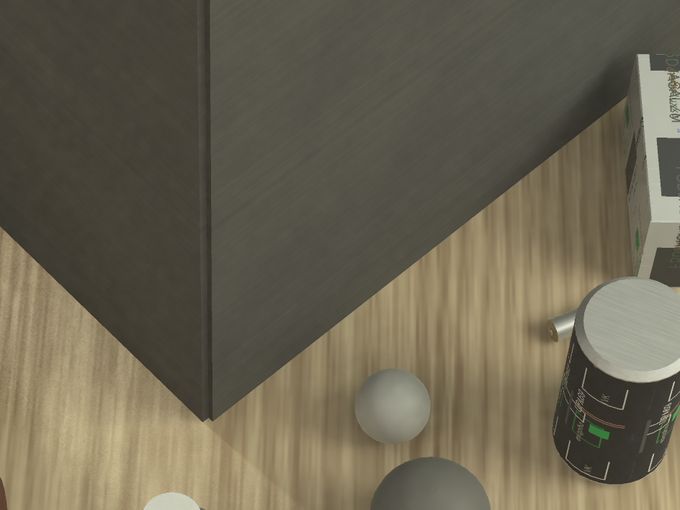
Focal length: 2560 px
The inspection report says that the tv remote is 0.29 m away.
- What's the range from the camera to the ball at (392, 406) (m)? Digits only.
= 1.43
